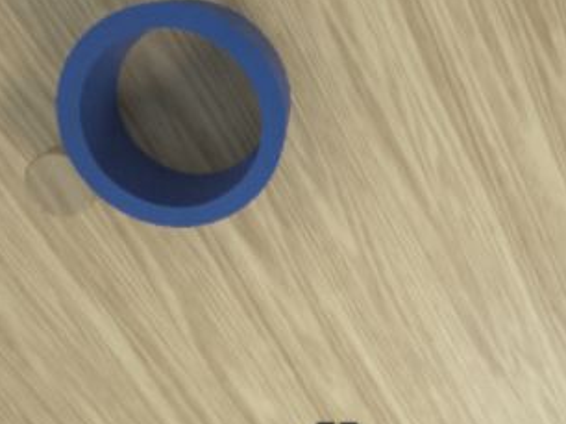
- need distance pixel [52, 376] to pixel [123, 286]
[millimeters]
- 77 millimeters
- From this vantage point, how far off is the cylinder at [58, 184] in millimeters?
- 279 millimeters
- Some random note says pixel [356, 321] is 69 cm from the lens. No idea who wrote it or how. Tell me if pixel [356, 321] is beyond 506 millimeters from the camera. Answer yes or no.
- no
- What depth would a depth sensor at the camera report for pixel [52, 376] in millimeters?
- 358 millimeters
